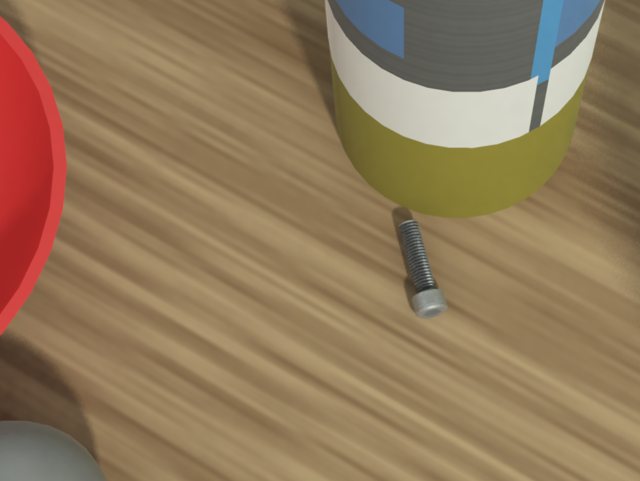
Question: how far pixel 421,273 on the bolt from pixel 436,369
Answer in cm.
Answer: 2.3 centimeters

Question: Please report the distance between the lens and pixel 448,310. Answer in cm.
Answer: 36.8 centimeters

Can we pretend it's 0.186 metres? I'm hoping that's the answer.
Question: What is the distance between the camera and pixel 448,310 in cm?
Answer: 36.8 centimeters

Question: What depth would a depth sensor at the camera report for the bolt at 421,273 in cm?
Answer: 36.6 centimeters

